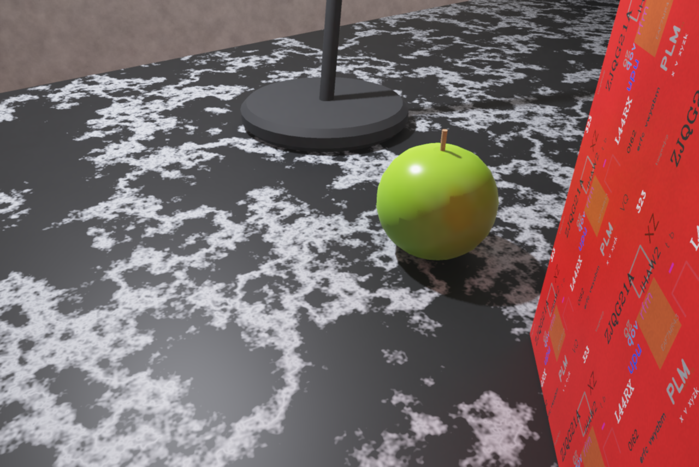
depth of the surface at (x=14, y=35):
203cm.
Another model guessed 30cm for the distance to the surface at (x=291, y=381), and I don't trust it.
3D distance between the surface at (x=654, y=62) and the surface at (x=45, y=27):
243cm.
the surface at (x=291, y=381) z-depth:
20cm.
